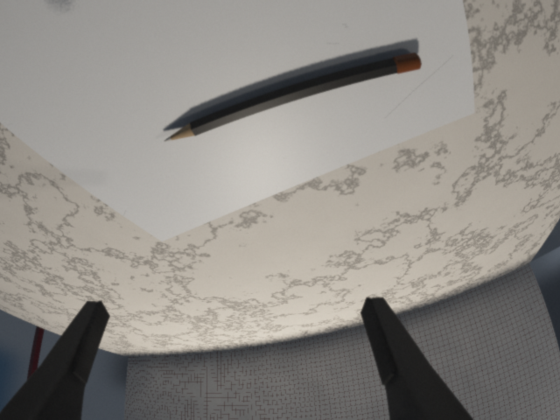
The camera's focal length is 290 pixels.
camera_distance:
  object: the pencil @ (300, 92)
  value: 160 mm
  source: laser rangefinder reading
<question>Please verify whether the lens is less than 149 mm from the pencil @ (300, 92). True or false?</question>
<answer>False</answer>
